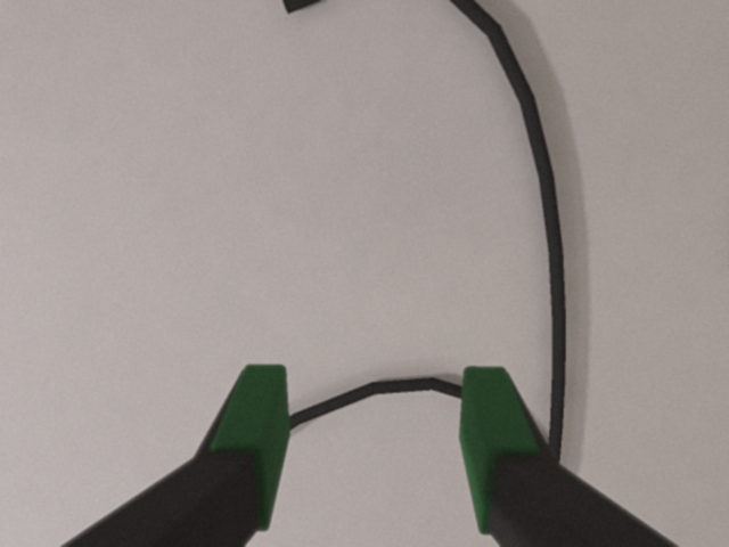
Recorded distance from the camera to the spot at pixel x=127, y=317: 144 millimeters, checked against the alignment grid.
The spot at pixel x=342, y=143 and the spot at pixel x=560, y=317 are 67 millimeters apart.
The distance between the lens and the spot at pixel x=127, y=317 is 144 millimeters.
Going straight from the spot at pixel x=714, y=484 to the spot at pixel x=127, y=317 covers 166 millimeters.
